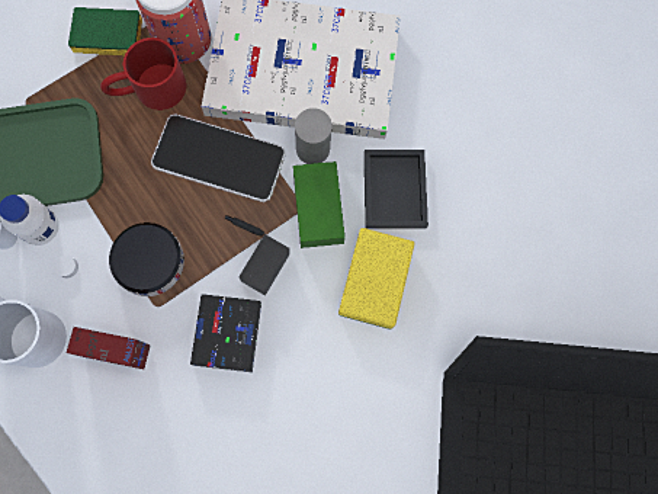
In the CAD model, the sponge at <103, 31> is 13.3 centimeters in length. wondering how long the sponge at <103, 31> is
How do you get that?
Physical size = 13.3 cm (as stated)
No estimate is needed, so the answer is 13.3 cm.
